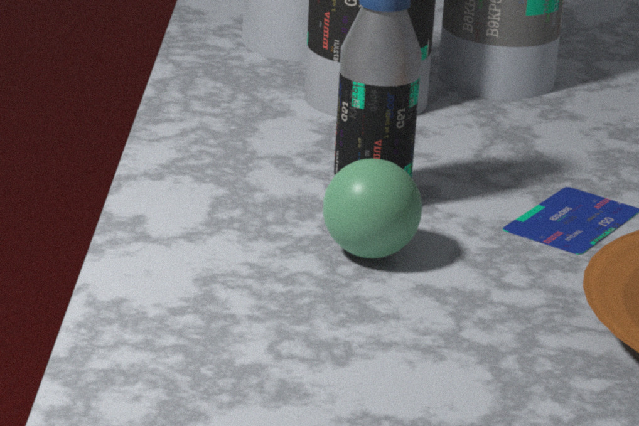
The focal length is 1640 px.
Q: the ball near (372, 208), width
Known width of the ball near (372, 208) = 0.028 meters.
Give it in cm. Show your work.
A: Real size ≈ 2.8 cm (from the question)
Answer: 2.8 cm
